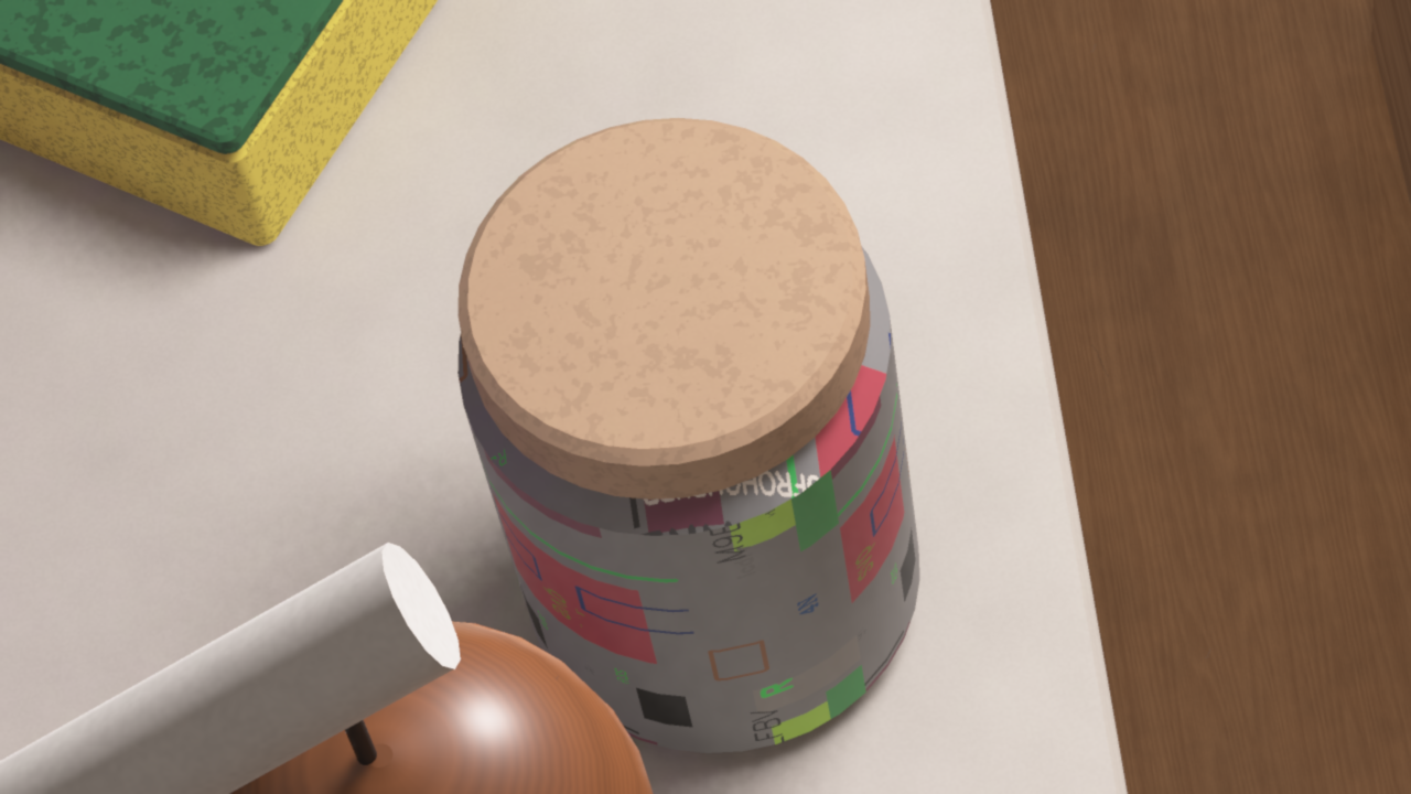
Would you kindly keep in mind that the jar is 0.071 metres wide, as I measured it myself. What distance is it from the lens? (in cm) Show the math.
True size = 7.1 cm (from the question)
Endpoints: (486, 476), (898, 394)
Size in pixels = √((898 − 486)² + (476 − 394)²) = 420 px
Focal length ≈ 3870 px
Depth = focal length × true size / size in pixels = 3870 × 7.1 / 420 = 65.4 cm
